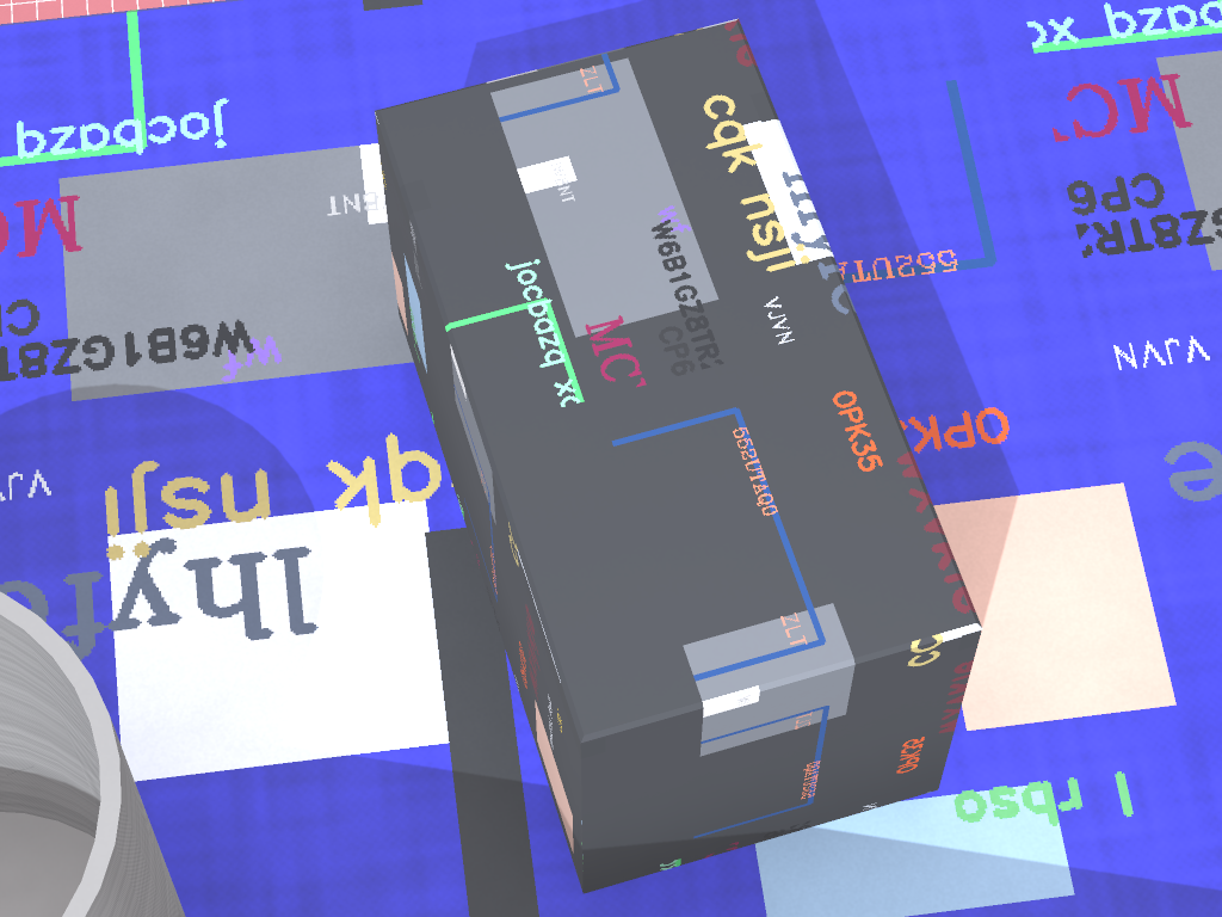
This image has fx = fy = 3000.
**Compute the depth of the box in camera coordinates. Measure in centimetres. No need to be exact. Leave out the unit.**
49

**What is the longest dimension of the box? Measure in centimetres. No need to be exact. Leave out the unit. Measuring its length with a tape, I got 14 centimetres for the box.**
14

